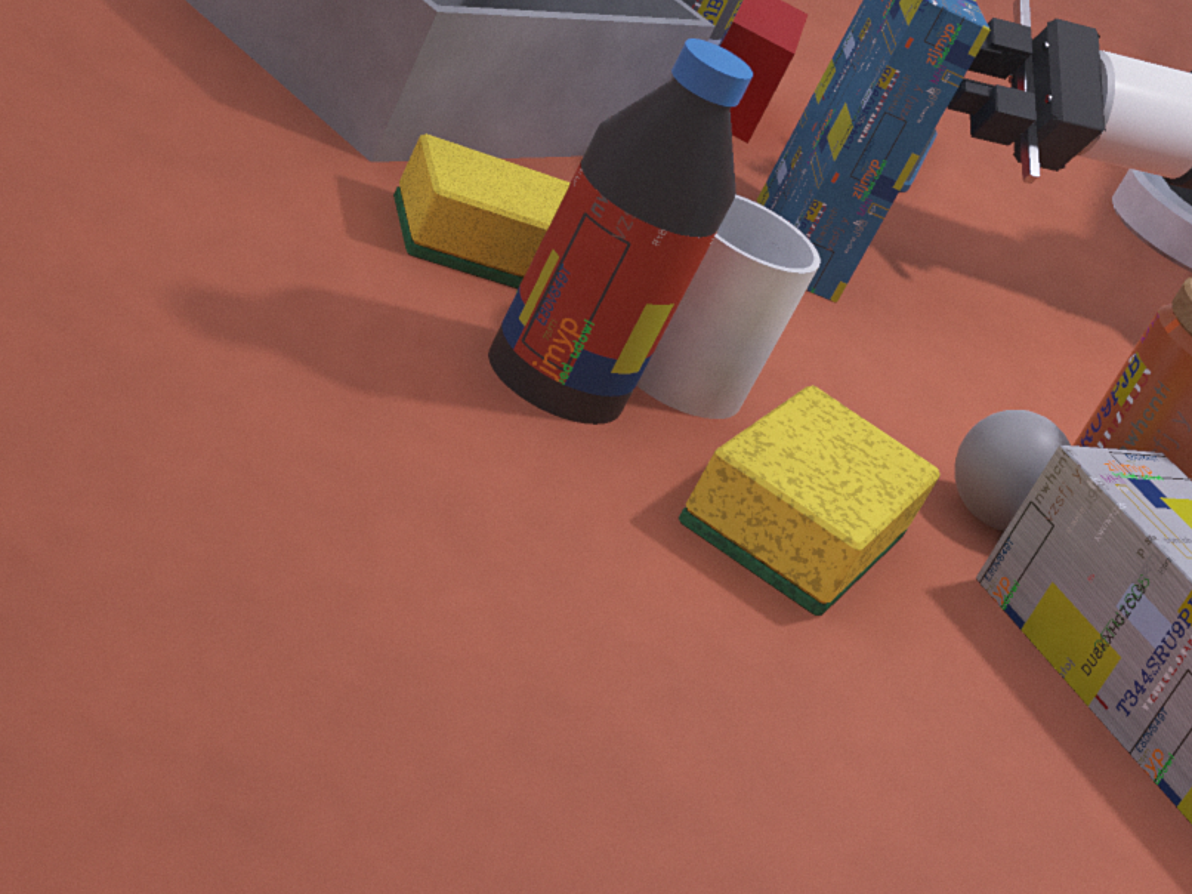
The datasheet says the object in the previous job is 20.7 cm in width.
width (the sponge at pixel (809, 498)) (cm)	8.1
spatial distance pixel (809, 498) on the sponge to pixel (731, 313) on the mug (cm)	11.4
